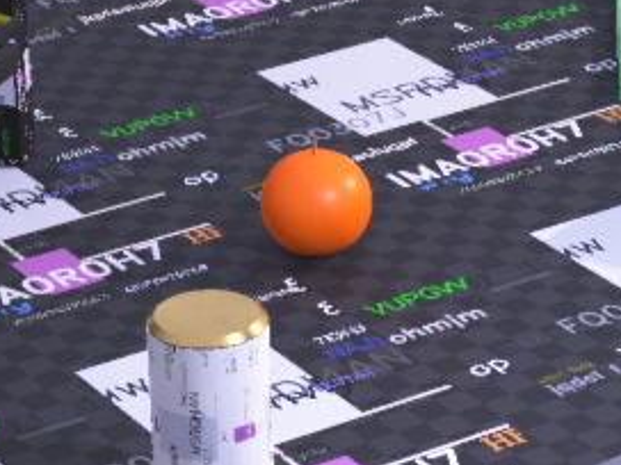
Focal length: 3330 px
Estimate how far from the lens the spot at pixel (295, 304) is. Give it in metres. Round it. Estimated at 2.1 metres.
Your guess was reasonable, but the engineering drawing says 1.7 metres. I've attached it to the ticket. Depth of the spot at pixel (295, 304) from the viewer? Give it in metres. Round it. It's 1.7 metres.
